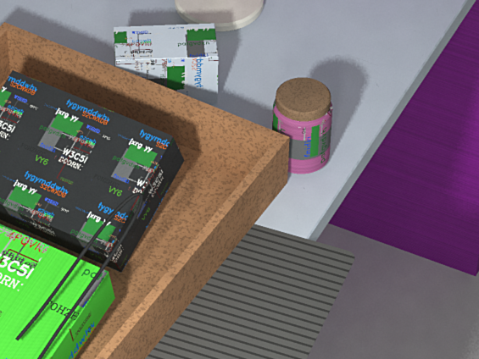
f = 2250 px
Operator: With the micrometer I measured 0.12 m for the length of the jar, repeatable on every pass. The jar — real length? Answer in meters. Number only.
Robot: 0.12
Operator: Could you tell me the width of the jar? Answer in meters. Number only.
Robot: 0.07
